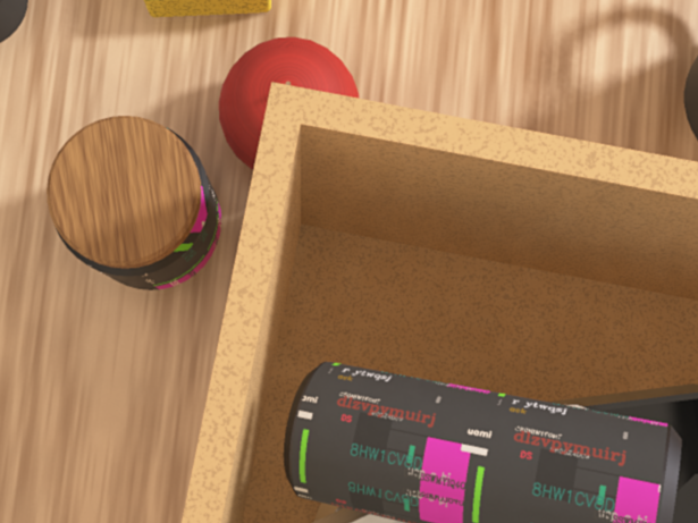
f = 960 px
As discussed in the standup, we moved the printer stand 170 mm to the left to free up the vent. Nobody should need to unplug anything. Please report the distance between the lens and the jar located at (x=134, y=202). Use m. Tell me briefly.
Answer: 0.45 metres.
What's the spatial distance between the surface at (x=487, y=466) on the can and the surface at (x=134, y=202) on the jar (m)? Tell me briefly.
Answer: Just about 0.215 metres.
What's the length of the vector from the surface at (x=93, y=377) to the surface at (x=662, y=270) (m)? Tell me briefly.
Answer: roughly 0.309 metres
